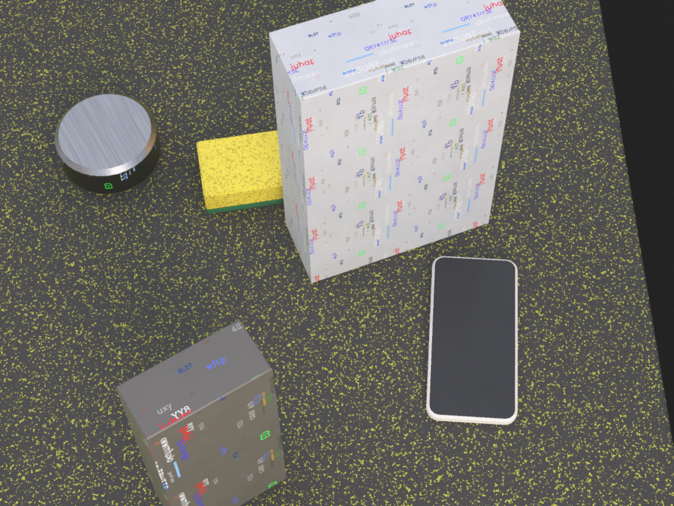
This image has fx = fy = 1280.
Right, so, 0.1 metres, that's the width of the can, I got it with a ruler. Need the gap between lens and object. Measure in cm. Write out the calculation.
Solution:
True size = 10.0 cm, as given
Endpoints: (59, 160), (156, 127)
Size in the image = √((156 − 59)² + (160 − 127)²) = 102 px
Distance = focal length × true size ÷ size in the image = 1280 × 10.0 ÷ 102 = 125.5 cm
